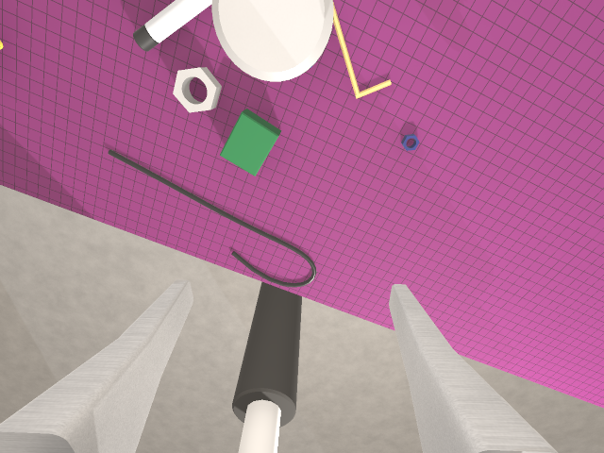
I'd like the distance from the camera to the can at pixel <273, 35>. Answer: 13.8 centimetres
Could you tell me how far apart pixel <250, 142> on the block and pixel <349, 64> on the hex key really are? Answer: 10.2 centimetres
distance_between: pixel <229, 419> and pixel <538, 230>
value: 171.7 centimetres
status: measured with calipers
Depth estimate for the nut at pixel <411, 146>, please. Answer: 28.9 centimetres
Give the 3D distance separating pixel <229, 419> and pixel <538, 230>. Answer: 171.7 centimetres
